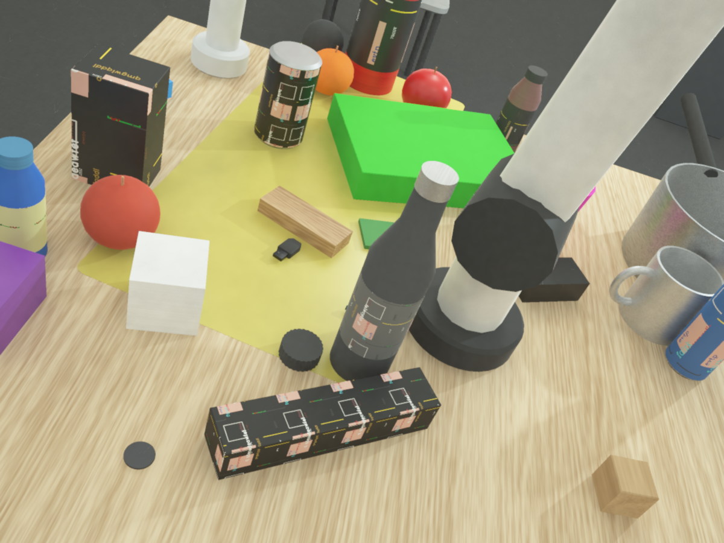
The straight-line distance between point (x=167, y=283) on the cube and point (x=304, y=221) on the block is 22 centimetres.
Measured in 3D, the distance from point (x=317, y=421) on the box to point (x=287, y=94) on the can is 44 centimetres.
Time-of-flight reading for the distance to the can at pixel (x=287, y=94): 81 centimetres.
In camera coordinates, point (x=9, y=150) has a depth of 55 centimetres.
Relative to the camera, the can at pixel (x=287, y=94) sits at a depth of 81 centimetres.
